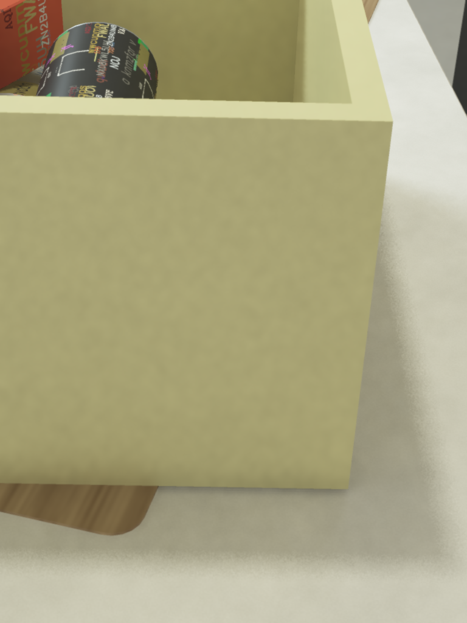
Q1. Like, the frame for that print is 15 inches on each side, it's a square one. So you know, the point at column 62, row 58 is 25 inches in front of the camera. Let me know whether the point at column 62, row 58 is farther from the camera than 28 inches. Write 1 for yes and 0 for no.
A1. 0

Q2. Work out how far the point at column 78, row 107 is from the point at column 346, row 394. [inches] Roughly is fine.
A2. 8

